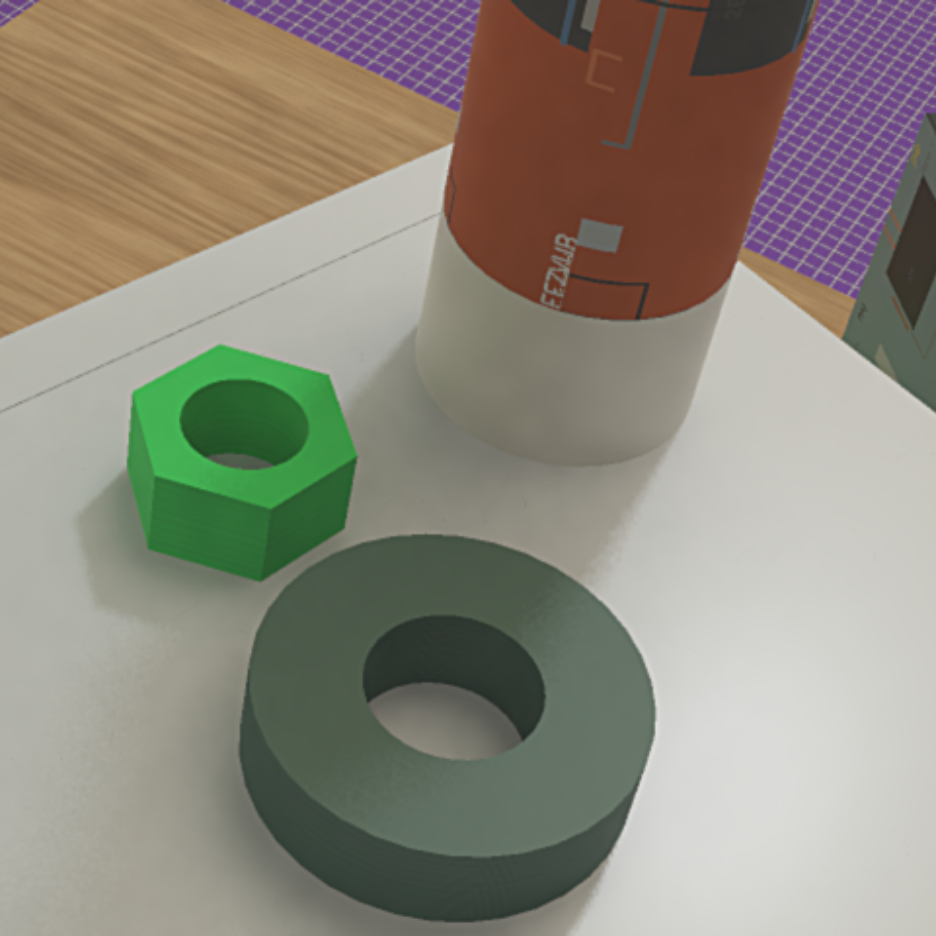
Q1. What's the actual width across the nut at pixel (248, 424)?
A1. About 4.3 centimetres.

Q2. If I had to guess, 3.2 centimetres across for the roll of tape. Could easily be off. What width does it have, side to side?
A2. About 6.9 centimetres.

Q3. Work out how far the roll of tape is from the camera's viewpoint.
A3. About 37.4 centimetres.

